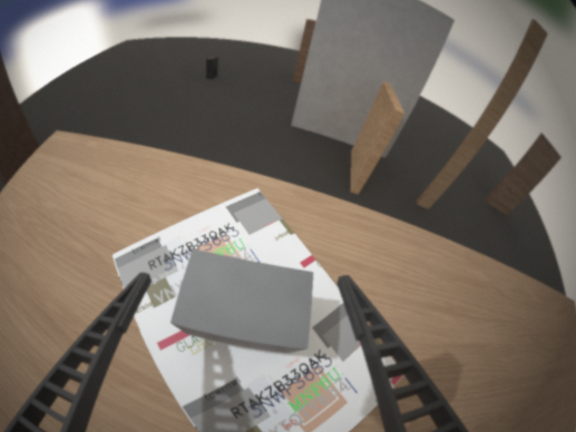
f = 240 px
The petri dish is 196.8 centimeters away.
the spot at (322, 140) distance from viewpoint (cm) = 179.5
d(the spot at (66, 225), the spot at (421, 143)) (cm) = 285.2
